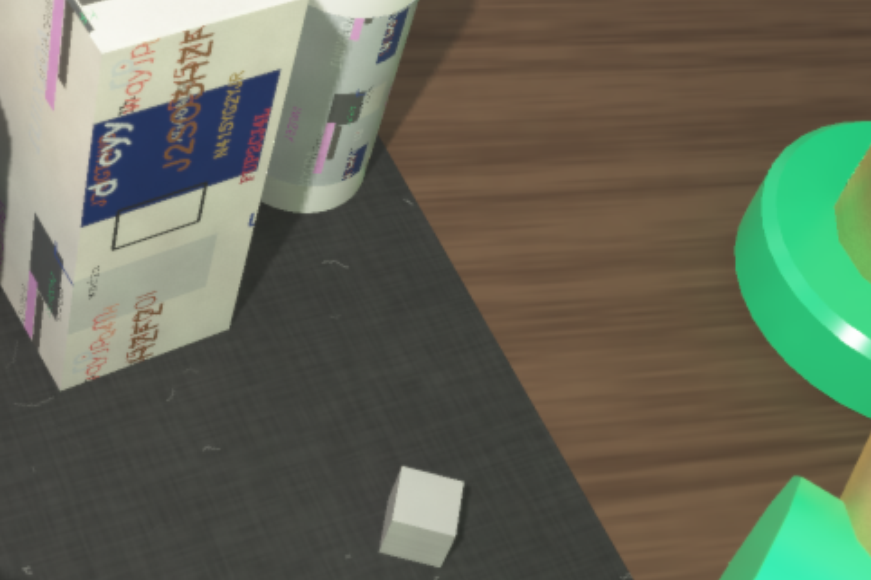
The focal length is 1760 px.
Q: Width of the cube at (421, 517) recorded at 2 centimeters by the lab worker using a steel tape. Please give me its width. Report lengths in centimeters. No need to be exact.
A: 2 centimeters
